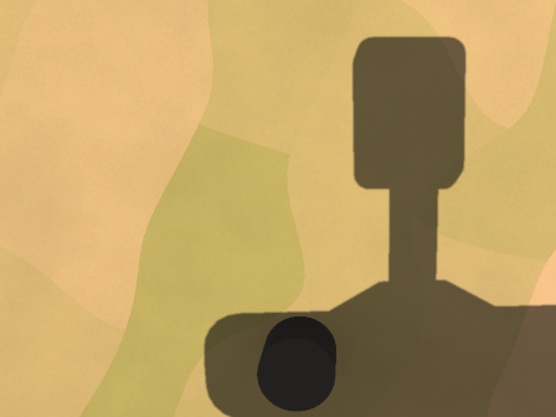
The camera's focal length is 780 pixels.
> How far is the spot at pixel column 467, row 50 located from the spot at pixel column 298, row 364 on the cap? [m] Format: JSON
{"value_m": 0.119}
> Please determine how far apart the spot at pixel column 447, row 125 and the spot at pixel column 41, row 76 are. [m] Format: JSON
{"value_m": 0.137}
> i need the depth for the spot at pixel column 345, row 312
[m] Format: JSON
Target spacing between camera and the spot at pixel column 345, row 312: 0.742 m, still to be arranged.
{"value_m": 0.277}
